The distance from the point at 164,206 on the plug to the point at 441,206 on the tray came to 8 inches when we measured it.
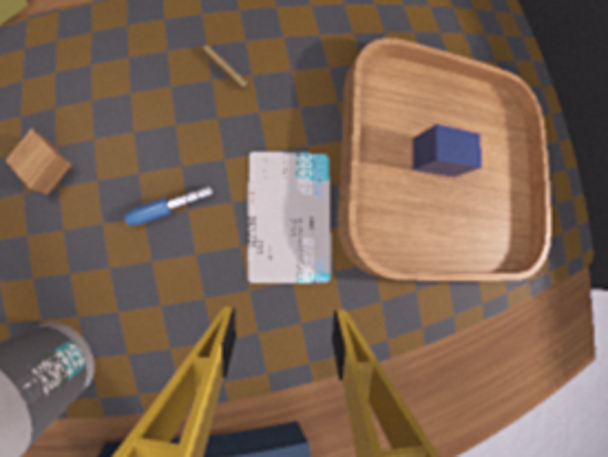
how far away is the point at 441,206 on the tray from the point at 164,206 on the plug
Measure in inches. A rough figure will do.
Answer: 8 inches
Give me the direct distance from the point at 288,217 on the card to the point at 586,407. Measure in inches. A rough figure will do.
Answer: 79 inches
